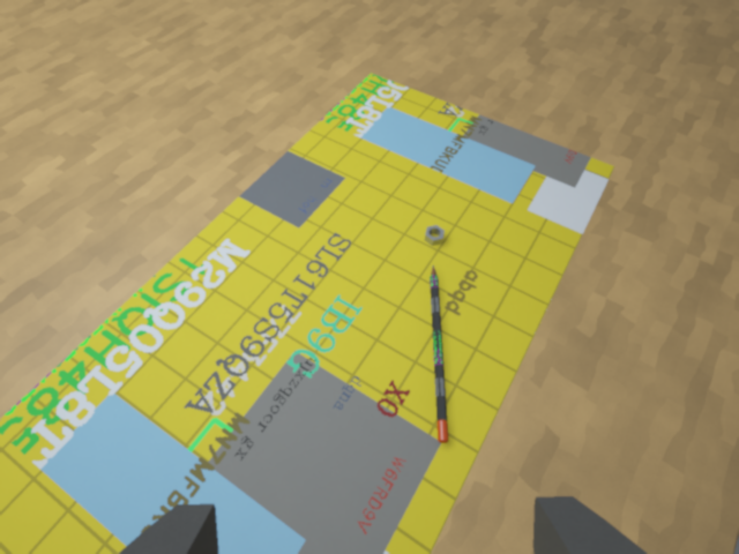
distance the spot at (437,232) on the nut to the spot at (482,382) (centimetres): 14.4
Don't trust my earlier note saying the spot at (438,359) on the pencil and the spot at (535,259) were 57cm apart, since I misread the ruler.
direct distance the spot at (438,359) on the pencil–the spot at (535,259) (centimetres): 13.8
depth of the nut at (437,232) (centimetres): 41.7
